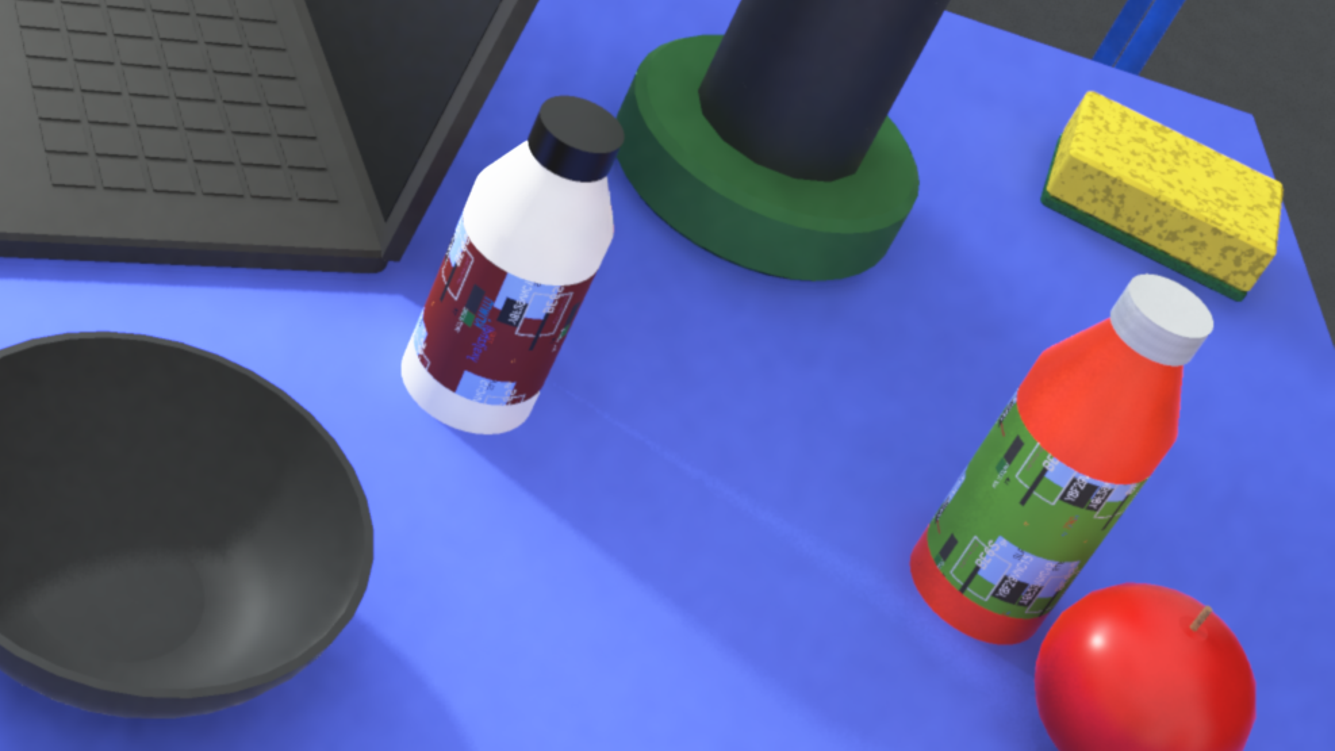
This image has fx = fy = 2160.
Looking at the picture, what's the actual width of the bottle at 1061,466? 5.1 cm
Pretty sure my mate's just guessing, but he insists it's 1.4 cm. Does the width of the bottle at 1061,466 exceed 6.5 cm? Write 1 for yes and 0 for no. 0
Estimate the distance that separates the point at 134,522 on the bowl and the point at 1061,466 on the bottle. 30.8 cm
